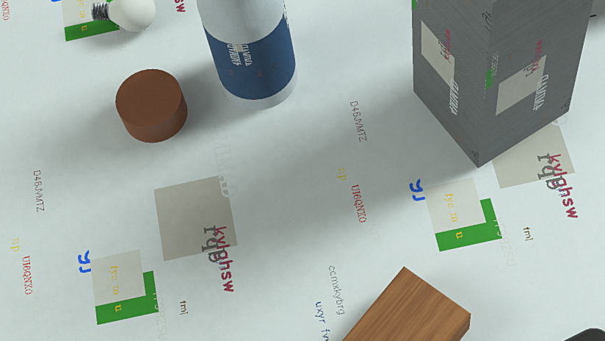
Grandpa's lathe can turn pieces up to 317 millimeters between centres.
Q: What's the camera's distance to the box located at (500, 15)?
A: about 615 millimeters
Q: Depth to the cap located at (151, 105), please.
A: about 792 millimeters
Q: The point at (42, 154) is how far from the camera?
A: about 810 millimeters
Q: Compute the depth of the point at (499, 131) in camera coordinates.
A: about 740 millimeters
